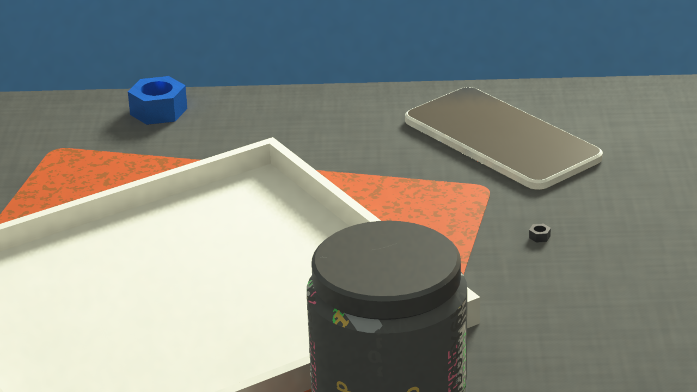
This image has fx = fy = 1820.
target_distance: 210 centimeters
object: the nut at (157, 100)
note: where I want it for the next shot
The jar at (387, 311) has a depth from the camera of 96 centimeters.
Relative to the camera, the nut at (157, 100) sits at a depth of 137.7 centimeters.
